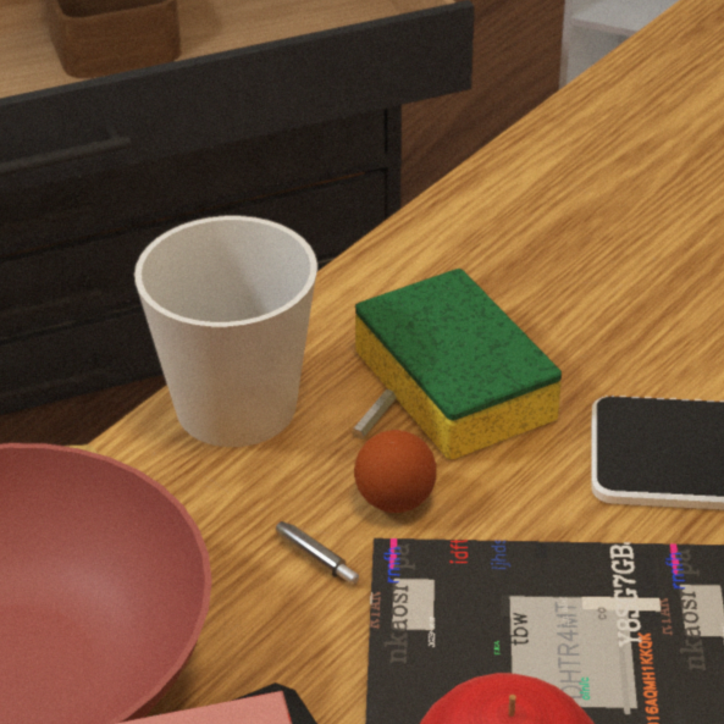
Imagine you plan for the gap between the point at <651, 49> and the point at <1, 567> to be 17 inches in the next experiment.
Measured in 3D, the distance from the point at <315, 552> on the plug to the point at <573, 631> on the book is 5 inches.
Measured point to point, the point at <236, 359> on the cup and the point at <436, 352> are 4.4 inches apart.
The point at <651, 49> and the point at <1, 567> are 23.4 inches apart.
